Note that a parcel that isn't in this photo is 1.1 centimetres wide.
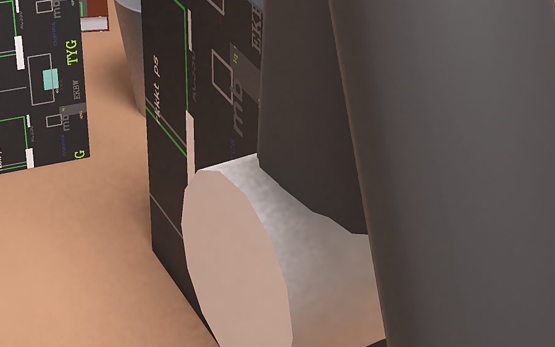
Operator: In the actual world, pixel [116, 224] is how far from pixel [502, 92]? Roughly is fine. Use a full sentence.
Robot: As the crow flies, pixel [116, 224] to pixel [502, 92] is 48 centimetres.
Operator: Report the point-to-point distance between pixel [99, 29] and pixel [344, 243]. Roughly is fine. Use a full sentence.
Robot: In the real scene, pixel [99, 29] and pixel [344, 243] are separated by 62 centimetres, point to point.
